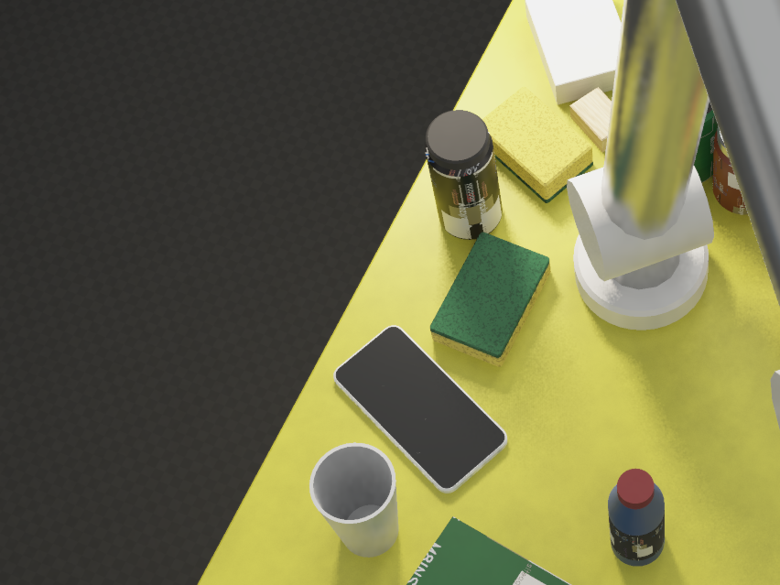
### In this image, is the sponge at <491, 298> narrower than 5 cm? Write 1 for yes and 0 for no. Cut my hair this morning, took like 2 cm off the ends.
0

